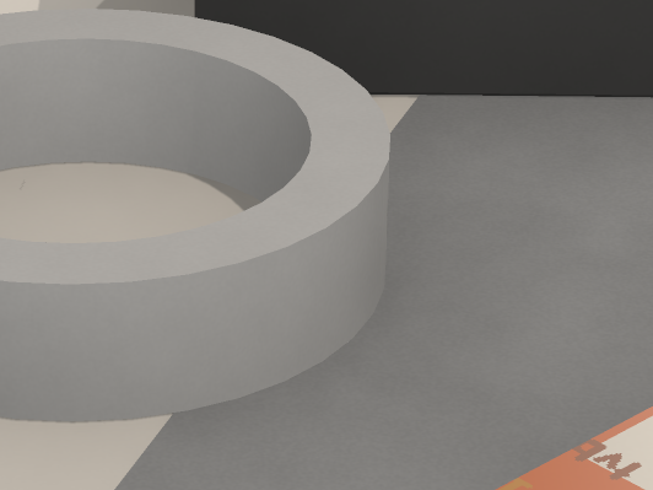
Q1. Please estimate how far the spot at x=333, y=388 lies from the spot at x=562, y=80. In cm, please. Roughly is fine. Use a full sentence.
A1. The Euclidean distance from the spot at x=333, y=388 to the spot at x=562, y=80 measures 12 cm.

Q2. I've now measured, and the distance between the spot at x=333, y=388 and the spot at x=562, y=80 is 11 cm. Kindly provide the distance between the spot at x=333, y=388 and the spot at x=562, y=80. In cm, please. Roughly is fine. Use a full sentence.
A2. The Euclidean distance from the spot at x=333, y=388 to the spot at x=562, y=80 measures 11 cm.

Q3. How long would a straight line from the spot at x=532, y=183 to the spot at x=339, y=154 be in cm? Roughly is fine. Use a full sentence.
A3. The spot at x=532, y=183 and the spot at x=339, y=154 are 5 cm apart.

